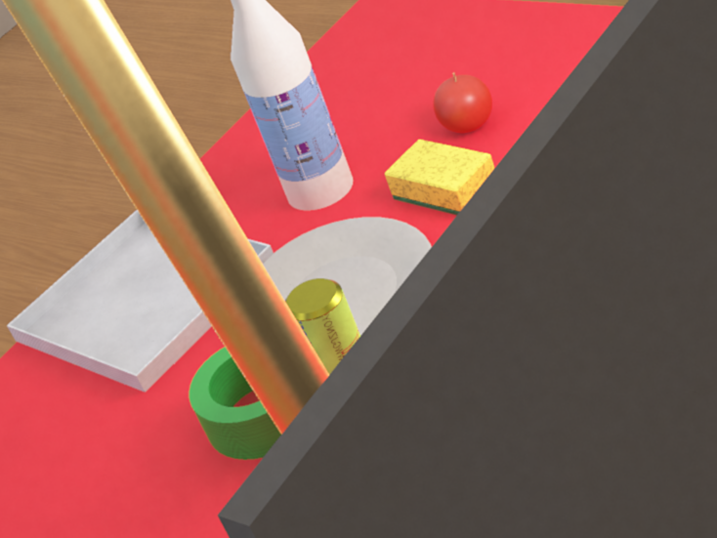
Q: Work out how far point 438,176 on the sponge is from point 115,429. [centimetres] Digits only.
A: 41.4
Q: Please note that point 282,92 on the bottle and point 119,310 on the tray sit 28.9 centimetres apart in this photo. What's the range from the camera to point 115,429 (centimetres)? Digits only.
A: 138.5
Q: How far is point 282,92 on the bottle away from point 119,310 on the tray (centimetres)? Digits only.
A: 28.9
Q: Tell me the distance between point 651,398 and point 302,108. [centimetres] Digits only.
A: 61.7
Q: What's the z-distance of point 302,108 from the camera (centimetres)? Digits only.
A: 149.9
